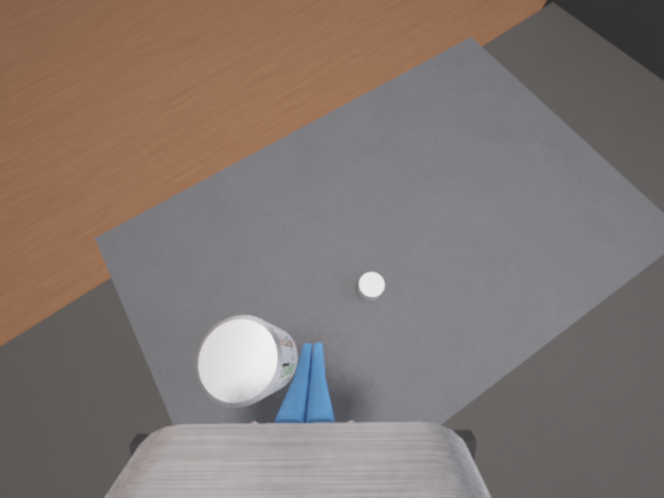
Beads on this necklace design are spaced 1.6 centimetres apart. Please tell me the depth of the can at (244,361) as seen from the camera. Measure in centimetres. 26 centimetres.
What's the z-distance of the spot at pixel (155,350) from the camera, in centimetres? 38 centimetres.
